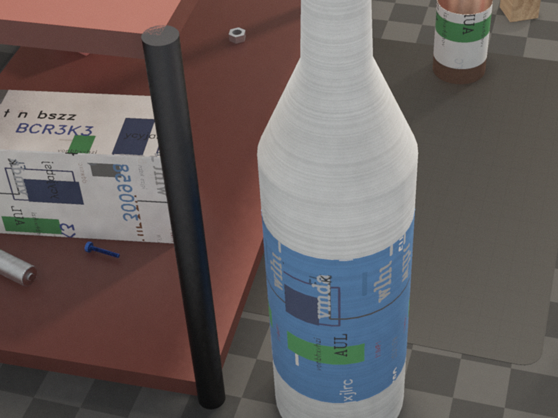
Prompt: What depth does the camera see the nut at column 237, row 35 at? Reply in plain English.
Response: About 34.3 in from the camera.

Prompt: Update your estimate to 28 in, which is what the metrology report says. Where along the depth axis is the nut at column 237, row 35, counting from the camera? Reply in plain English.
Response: It's 28 in, as stated.

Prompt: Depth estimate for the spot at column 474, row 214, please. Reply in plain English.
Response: It's 23.3 in away.

